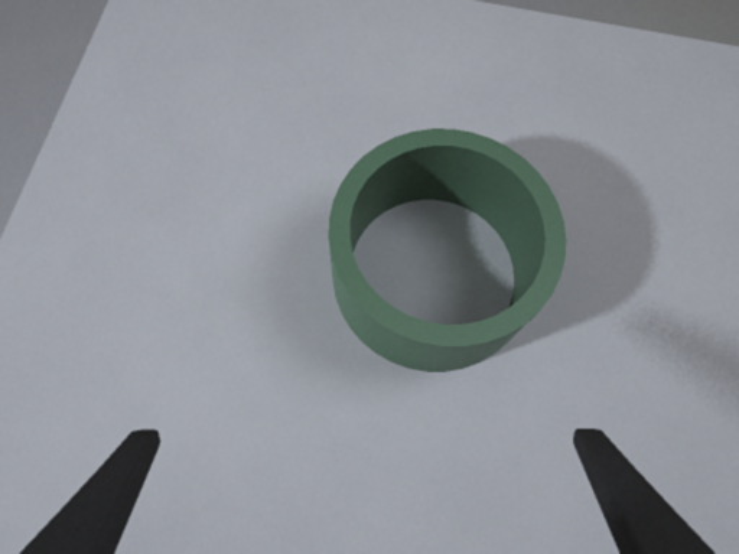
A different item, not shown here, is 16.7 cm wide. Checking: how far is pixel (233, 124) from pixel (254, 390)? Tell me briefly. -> About 13.5 cm, straight-line.
